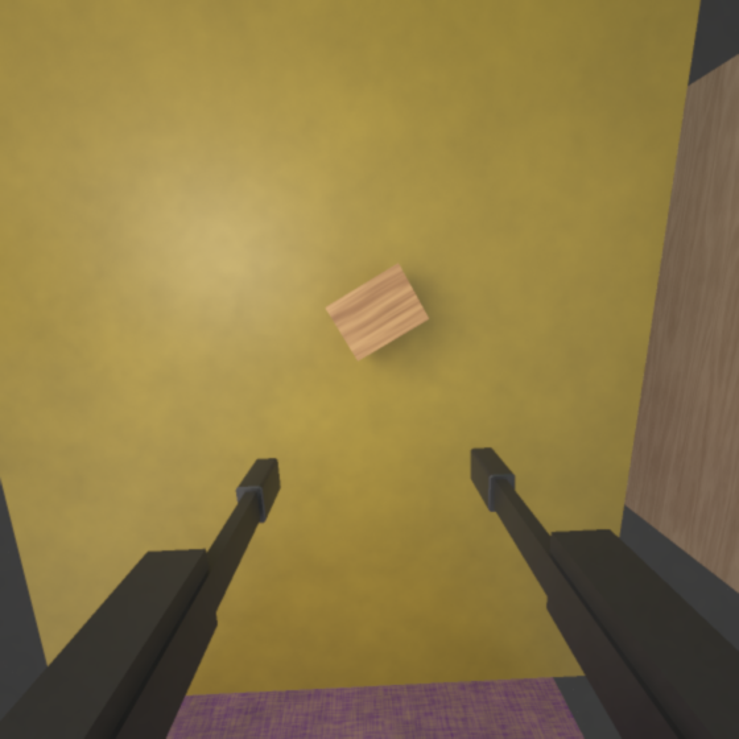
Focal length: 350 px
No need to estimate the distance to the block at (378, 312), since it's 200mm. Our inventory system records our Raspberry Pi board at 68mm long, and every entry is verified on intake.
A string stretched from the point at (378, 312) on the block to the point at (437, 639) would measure 293mm.
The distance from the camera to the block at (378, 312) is 200mm.
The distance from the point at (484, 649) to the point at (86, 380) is 391mm.
